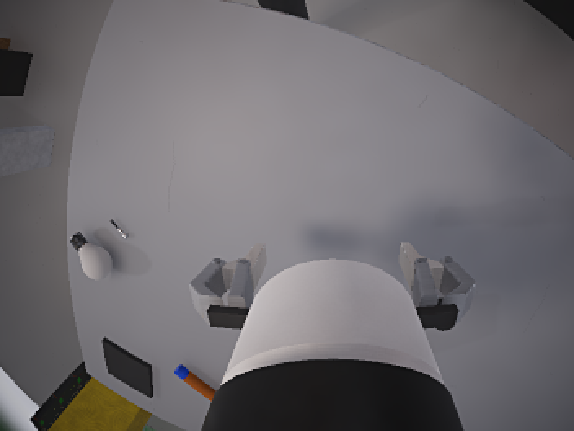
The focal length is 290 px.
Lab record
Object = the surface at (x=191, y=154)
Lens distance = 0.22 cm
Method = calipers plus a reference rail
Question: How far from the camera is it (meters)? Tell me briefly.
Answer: About 0.222 m, going by the photo. Is 0.22 cm a typo?

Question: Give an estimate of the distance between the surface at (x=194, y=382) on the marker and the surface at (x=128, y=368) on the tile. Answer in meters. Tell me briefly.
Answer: roughly 0.115 m

